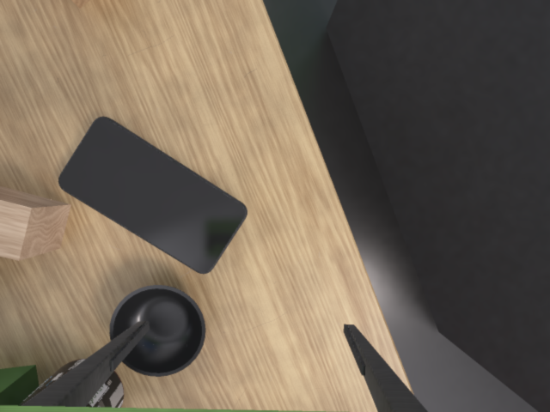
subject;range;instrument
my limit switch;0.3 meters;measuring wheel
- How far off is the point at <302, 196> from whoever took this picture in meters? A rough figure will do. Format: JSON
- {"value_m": 0.26}
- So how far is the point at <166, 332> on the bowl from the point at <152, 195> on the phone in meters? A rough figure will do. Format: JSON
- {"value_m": 0.12}
